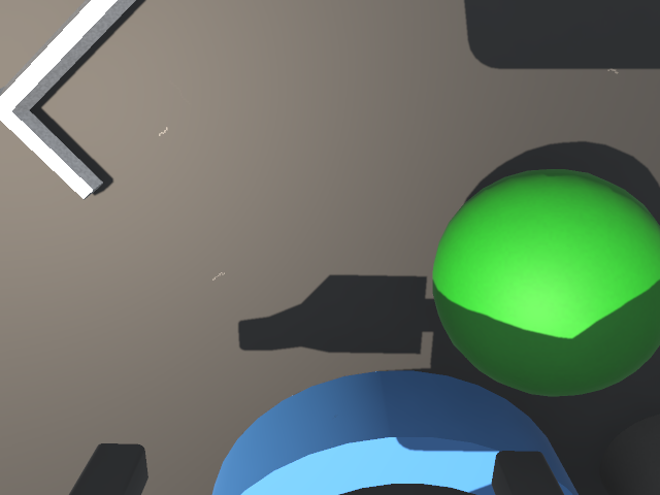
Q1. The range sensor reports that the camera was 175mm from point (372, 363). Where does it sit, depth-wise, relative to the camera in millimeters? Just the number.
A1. 175

